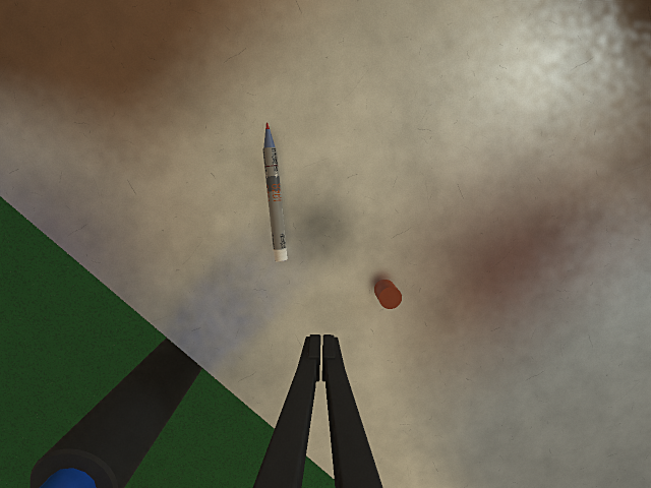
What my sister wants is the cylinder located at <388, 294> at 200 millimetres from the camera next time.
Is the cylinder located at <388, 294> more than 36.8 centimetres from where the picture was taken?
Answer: No.
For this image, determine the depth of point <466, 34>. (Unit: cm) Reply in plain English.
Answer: Looks like 25.8 centimetres.
